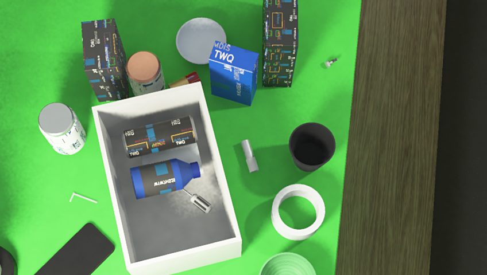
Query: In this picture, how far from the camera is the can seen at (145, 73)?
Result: About 1.59m from the camera.
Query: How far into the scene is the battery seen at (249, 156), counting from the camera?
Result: Approximately 1.65m.
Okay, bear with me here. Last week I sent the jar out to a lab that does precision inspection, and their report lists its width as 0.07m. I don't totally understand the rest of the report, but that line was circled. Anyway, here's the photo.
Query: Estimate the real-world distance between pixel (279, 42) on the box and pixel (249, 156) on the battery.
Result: 0.27m
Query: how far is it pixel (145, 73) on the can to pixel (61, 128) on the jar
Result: It comes to 0.19m.
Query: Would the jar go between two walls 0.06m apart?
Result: Nope
